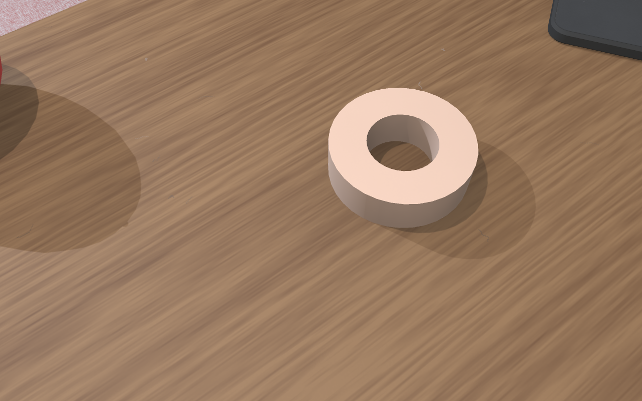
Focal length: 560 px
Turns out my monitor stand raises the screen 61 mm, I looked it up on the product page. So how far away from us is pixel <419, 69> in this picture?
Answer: About 299 mm.
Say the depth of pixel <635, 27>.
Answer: It's roughly 304 mm from the lens.
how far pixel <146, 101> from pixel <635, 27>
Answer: Just about 263 mm.
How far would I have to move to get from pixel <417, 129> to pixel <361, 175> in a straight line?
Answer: About 43 mm, straight-line.
